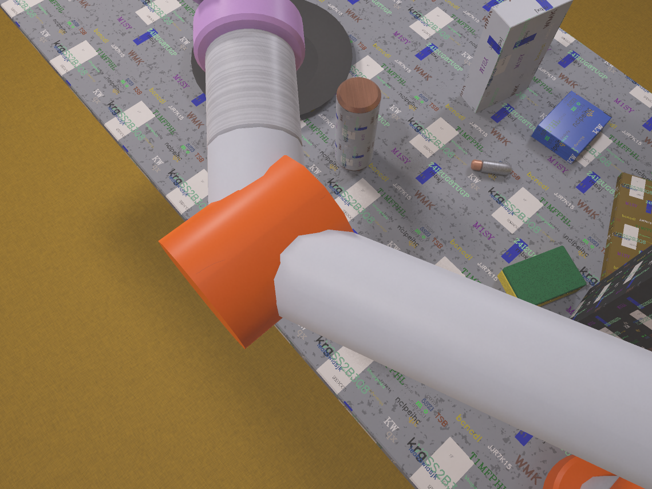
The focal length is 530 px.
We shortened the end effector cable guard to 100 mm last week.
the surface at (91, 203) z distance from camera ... 1436 mm.
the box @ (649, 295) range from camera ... 475 mm.
